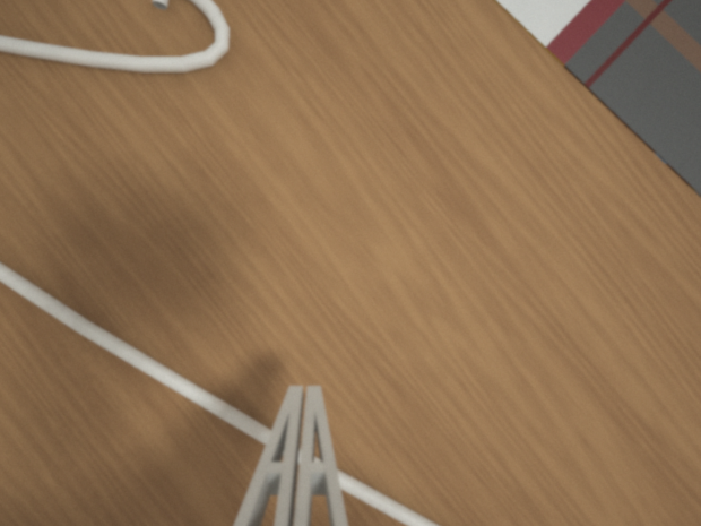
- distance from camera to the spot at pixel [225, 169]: 6 inches
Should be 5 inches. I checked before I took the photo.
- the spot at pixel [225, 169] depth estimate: 5 inches
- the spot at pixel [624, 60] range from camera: 5 inches
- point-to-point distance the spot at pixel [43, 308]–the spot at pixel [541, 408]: 5 inches
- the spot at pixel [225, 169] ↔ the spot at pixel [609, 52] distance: 4 inches
